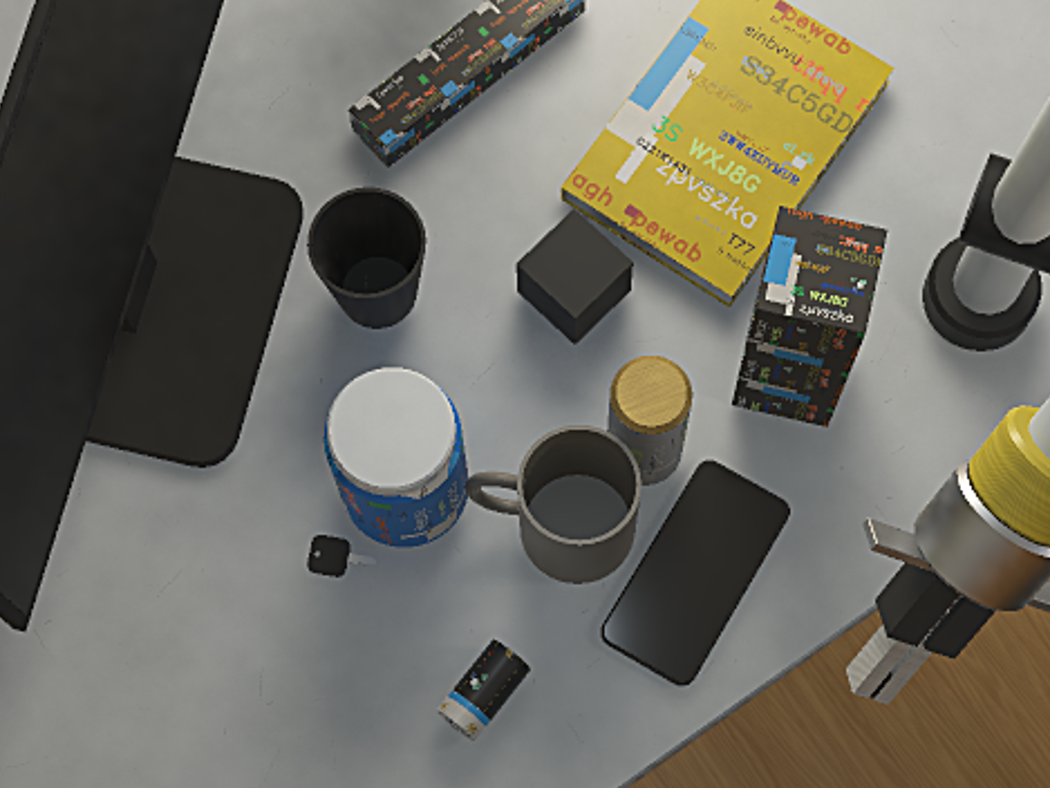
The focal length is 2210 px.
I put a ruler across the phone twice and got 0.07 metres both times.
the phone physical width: 0.07 metres.
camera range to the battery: 1.46 metres.
